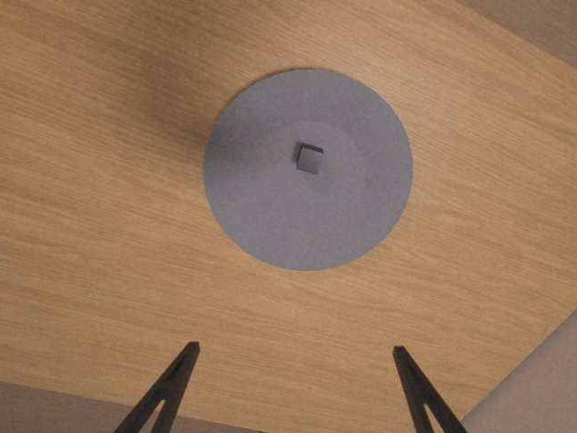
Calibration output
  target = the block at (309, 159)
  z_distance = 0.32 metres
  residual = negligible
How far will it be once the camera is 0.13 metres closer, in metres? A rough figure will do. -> 0.19 metres.
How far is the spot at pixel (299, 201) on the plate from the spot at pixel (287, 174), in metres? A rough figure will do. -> 0.04 metres.
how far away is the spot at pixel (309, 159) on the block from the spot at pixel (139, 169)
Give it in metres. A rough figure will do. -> 0.21 metres.
